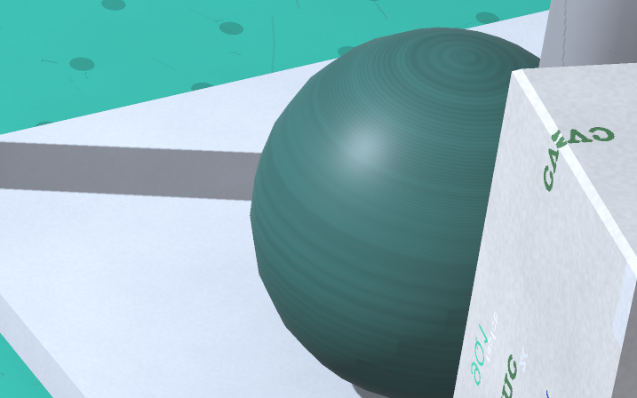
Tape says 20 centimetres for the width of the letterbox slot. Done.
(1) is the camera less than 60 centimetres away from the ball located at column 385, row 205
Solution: yes
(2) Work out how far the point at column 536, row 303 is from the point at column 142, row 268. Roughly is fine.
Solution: 24 centimetres
